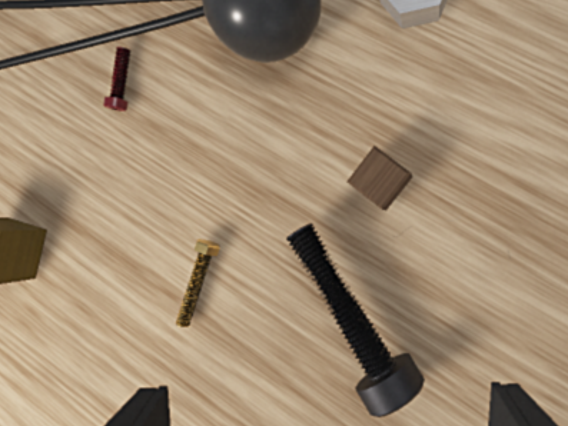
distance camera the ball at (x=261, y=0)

17.9 cm.

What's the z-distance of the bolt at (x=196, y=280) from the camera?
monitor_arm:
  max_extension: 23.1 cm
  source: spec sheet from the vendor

23.6 cm.

